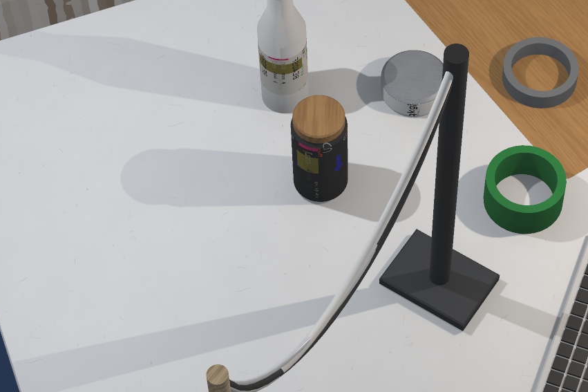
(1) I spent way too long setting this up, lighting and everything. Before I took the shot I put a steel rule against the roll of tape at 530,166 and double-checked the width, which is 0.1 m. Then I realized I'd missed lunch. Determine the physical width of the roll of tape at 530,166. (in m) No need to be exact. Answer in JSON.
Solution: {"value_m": 0.1}
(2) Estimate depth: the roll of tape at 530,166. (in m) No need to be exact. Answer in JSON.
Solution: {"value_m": 2.3}
